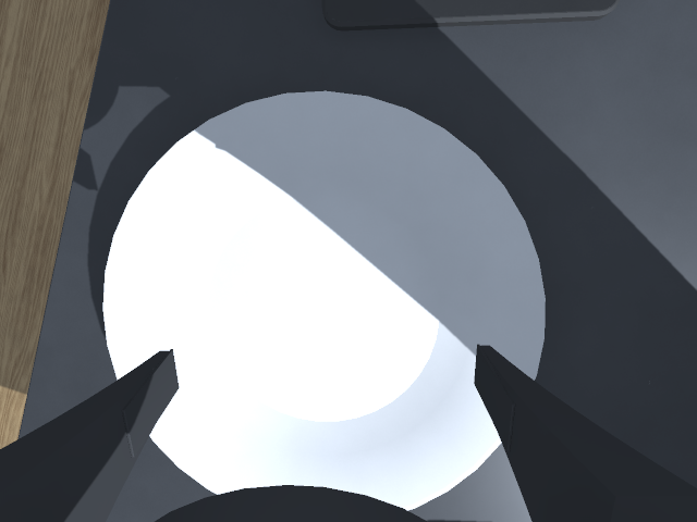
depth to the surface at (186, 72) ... 22.6 cm
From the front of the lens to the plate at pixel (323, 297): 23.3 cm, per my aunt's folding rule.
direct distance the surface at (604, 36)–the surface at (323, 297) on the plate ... 19.2 cm
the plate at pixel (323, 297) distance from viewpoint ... 23.3 cm
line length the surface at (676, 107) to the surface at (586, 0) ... 7 cm
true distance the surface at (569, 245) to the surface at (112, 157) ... 25 cm
